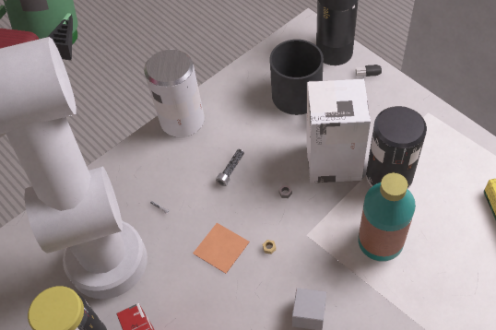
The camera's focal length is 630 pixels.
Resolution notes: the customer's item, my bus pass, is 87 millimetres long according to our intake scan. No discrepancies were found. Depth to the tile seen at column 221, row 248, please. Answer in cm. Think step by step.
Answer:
Real size ≈ 5.3 cm
Edge pixels: (205, 236), (236, 259)
Apparent size = √((236 - 205)² + (259 - 236)²) = 39 px
Depth = focal length · real size / apparent size = 630 · 5.3 / 39 = 85.6 cm
